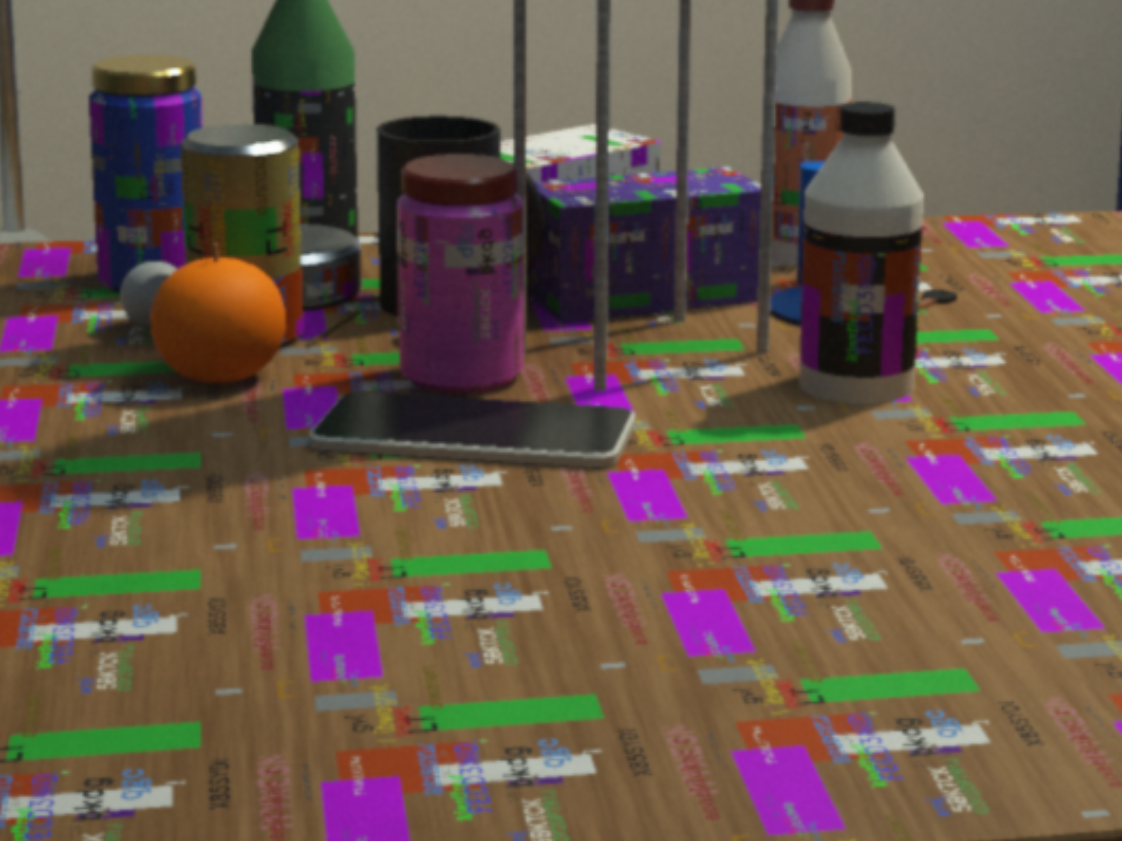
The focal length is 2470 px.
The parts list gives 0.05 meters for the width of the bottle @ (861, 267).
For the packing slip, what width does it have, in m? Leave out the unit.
0.05
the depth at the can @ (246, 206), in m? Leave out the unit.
1.09
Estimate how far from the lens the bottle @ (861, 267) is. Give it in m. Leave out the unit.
1.05
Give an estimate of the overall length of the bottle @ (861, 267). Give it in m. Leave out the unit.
0.13
